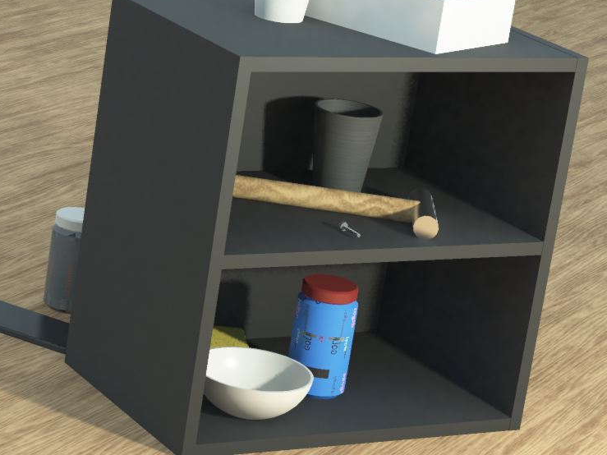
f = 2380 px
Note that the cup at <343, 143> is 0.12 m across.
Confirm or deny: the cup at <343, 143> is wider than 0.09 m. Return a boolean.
True
